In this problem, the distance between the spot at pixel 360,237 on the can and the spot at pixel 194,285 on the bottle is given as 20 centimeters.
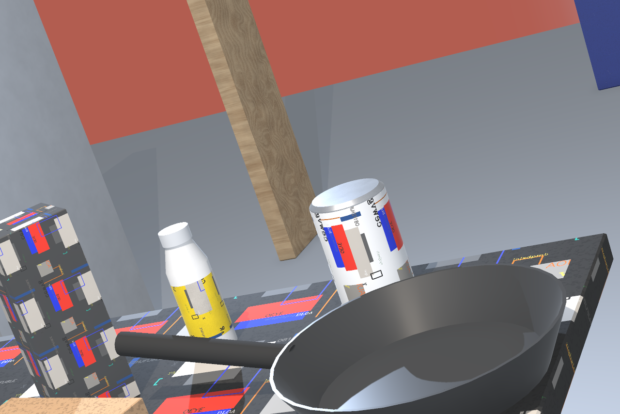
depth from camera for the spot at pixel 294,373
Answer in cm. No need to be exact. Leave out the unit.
121
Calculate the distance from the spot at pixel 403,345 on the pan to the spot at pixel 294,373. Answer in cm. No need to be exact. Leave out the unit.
13
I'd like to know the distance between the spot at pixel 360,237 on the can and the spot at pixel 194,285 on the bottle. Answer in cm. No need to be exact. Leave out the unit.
20
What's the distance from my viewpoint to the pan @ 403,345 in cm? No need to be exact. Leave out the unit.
126
